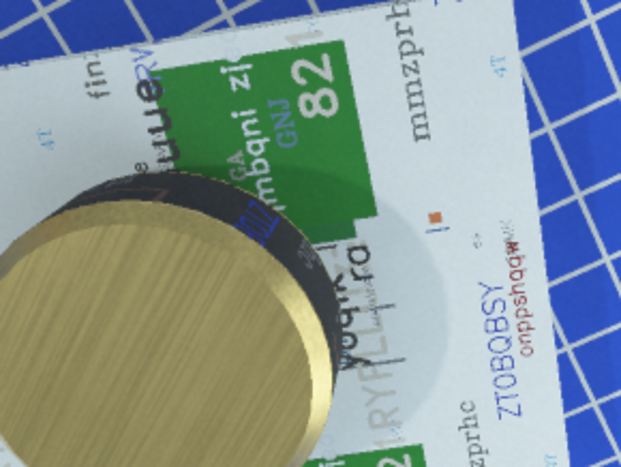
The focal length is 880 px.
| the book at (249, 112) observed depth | 223 mm. |
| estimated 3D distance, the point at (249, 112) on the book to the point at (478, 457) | 114 mm. |
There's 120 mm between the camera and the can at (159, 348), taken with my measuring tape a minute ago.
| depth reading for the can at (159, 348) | 120 mm. |
